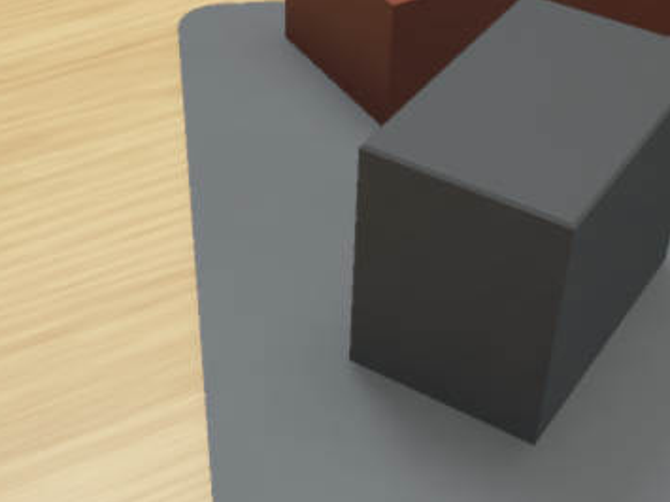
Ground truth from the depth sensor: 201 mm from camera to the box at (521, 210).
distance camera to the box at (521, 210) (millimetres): 201
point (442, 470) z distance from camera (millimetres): 224
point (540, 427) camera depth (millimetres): 227
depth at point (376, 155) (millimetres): 211
